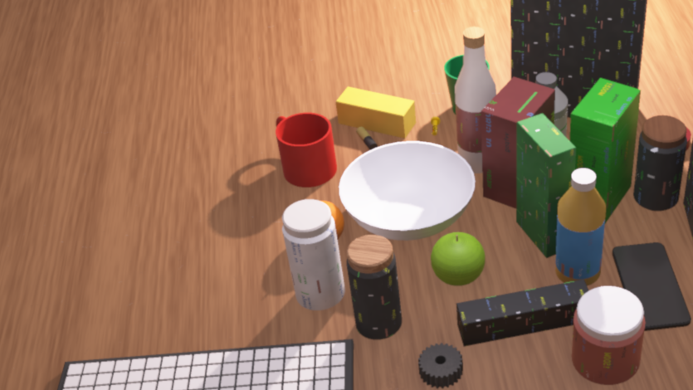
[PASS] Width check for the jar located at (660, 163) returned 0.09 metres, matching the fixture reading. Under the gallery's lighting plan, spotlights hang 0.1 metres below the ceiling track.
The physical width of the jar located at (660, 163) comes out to 0.09 metres.
